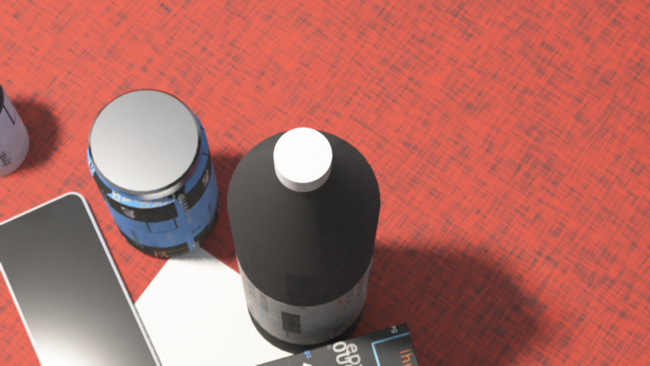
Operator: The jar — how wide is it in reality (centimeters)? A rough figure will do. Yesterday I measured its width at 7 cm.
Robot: 7 cm.
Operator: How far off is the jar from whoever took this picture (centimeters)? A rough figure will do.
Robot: 79 cm.
